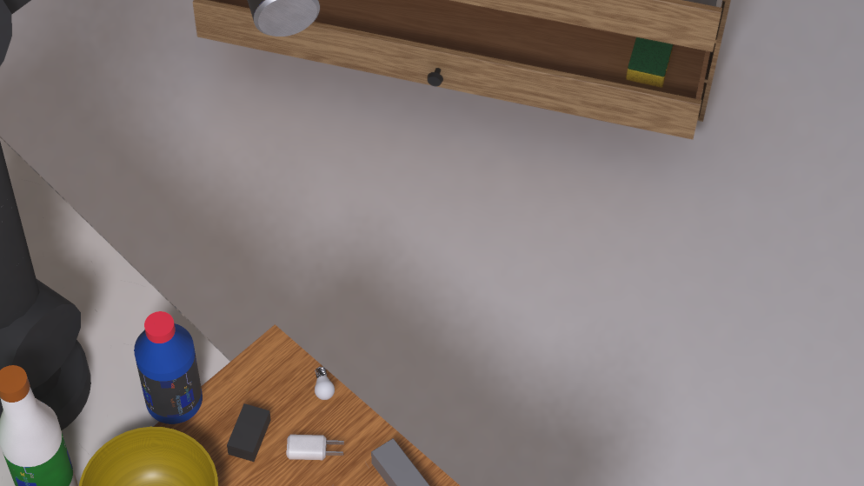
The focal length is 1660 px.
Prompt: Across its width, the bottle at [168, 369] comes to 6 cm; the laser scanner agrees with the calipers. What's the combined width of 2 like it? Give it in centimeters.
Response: 12

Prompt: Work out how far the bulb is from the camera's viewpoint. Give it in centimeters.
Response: 177

